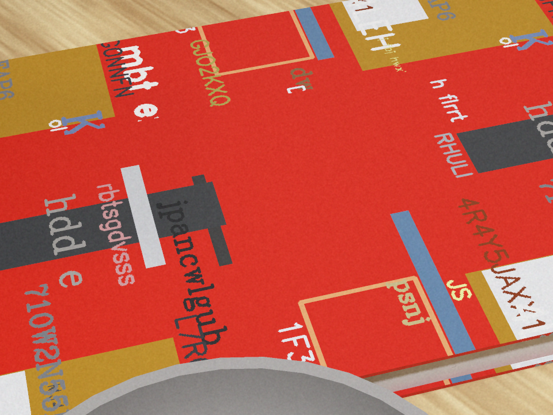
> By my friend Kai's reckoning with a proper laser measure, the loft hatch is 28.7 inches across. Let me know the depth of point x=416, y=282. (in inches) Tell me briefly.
It's 11.9 inches away.
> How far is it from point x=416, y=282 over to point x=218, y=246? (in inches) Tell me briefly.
About 1.9 inches, straight-line.
